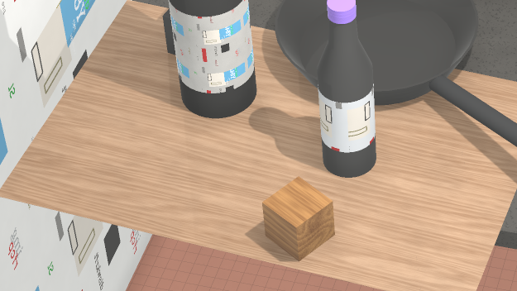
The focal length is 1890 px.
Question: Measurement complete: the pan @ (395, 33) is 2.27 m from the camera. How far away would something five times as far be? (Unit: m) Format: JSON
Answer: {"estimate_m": 11.35}

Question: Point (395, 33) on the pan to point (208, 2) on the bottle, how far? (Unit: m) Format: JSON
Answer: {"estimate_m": 0.3}

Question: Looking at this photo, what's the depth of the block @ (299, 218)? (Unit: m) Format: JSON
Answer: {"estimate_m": 1.98}

